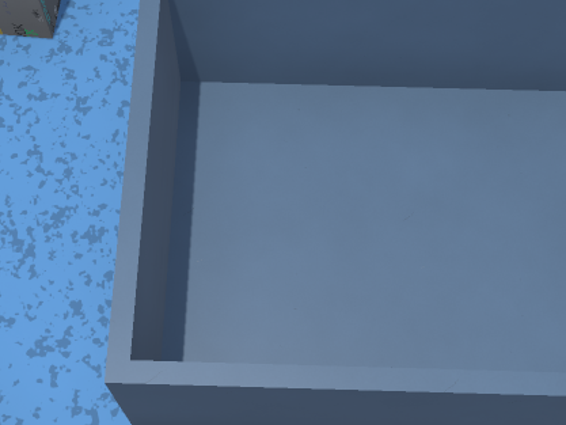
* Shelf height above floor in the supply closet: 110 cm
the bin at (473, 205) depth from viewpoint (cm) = 44
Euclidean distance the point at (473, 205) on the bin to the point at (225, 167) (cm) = 11
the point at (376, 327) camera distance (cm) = 42
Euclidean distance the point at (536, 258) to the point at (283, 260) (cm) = 11
